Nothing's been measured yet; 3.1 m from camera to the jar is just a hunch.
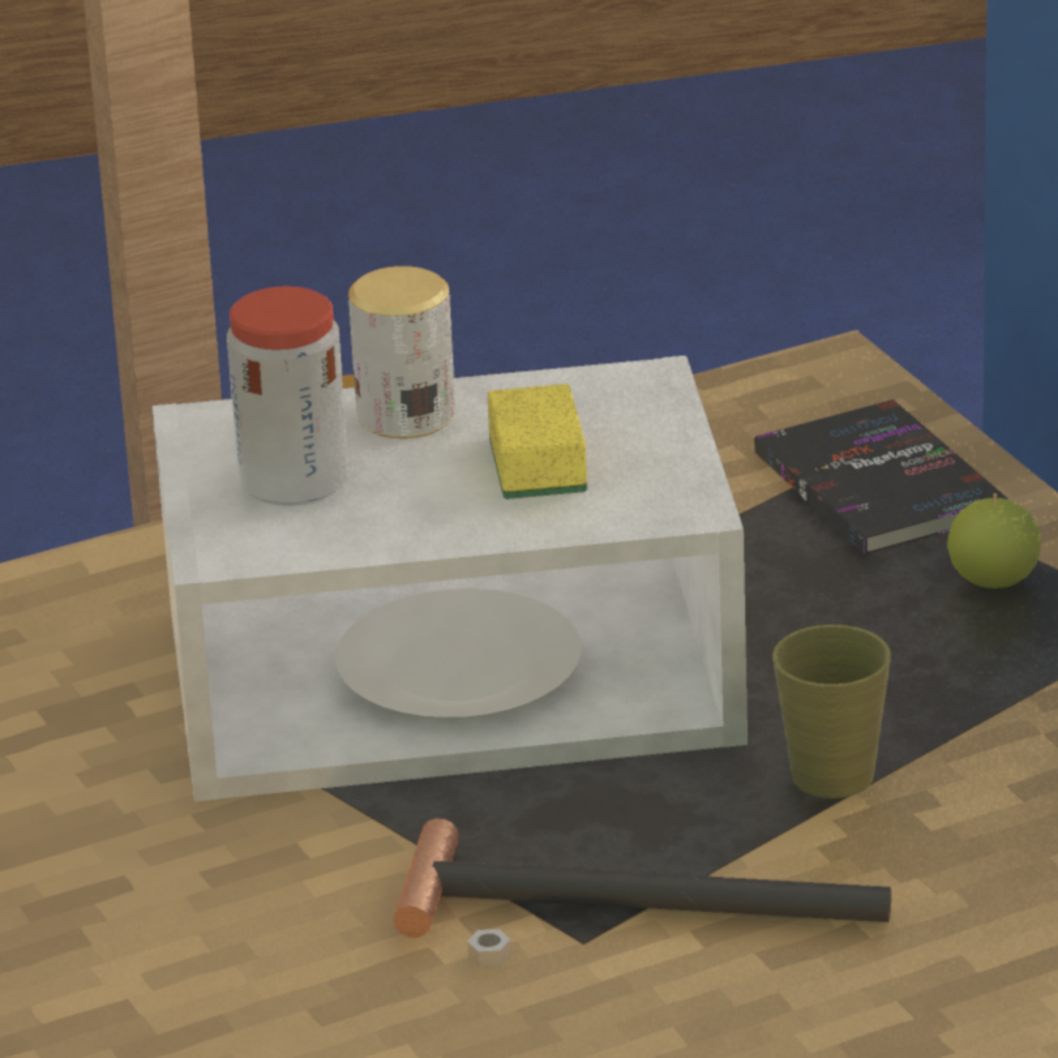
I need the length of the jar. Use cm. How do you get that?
Distance ~ 349.8 cm
Endpoints: (279, 287), (294, 504)
Size in the image = sqrt((294 - 279)**2 + (504 - 287)**2) = 218 px
Focal length ~ 4830 px
Actual size = distance * size in the image / focal length = 349.8 * 218 / 4830 = 15.8 cm
